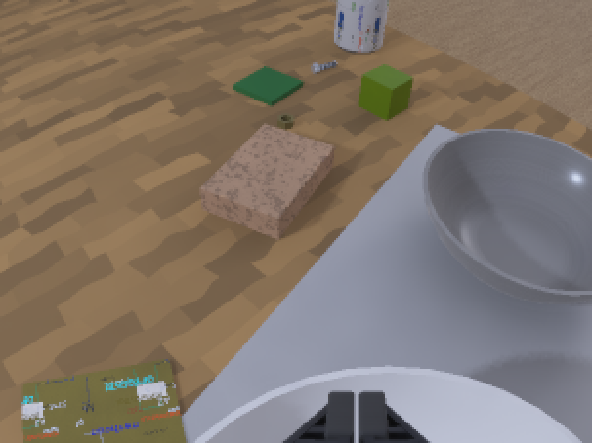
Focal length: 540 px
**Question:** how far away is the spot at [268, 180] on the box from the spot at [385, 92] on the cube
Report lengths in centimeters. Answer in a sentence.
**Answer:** I'd say 14.6 cm.

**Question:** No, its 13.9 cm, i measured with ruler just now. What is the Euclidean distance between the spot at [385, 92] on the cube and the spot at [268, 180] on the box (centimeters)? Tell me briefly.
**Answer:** According to the information above, 13.9 cm.

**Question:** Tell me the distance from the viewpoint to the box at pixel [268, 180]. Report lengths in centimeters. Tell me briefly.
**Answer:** Depth: 34.3 cm.

